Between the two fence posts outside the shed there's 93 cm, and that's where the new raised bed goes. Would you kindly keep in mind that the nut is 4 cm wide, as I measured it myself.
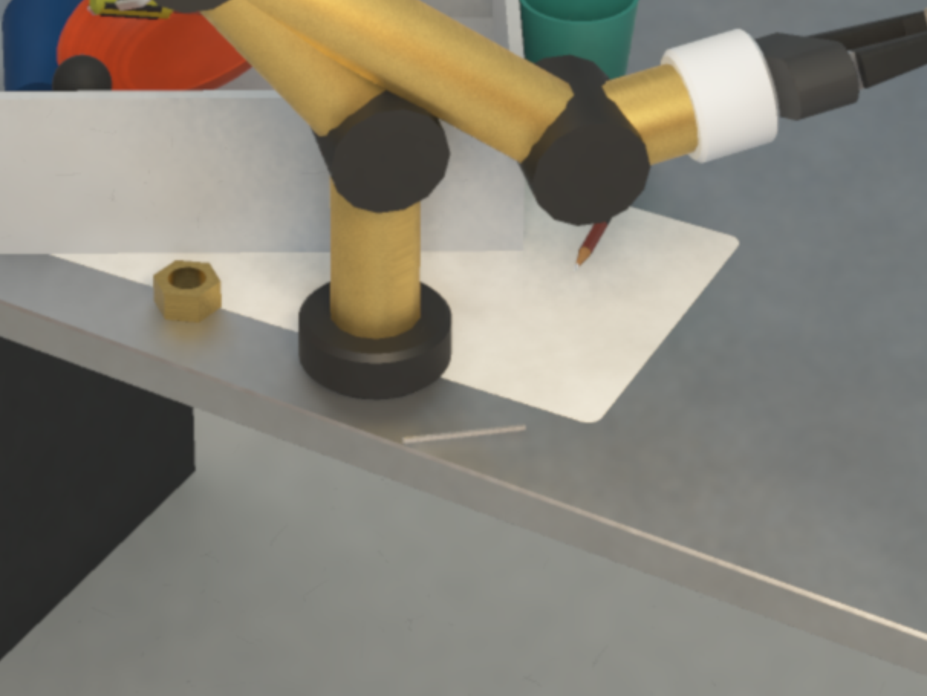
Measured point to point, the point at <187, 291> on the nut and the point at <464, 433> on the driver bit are 20 cm apart.
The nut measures 4 cm across.
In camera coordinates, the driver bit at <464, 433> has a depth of 220 cm.
